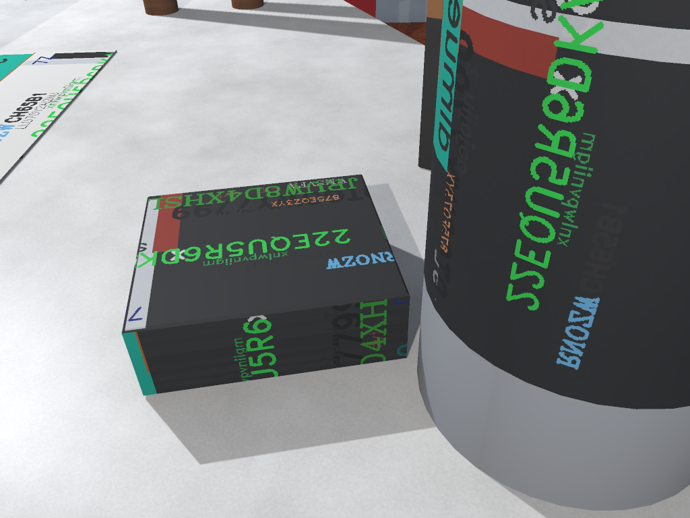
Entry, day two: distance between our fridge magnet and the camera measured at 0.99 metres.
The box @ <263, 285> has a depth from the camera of 0.18 metres.
